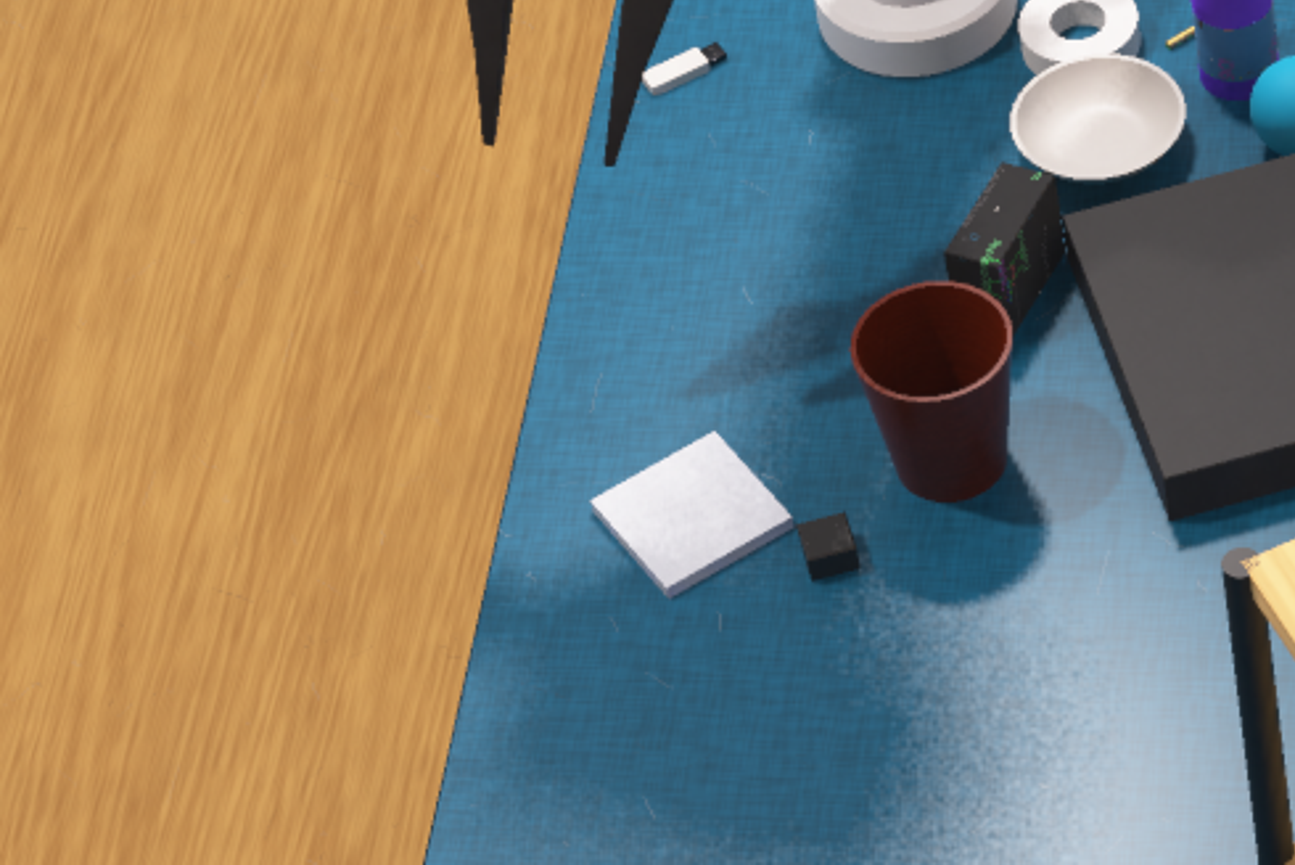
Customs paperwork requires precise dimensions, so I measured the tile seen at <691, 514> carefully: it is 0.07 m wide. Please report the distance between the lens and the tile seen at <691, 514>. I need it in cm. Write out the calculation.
Real size = 7.0 cm, as given
Opposite edges: (630, 549), (754, 478)
Size in the image = √((754 − 630)² + (549 − 478)²) = 143 px
Focal length ≈ 5990 px
Distance = focal length × real size / size in the image = 5990 × 7.0 / 143 = 293.2 cm
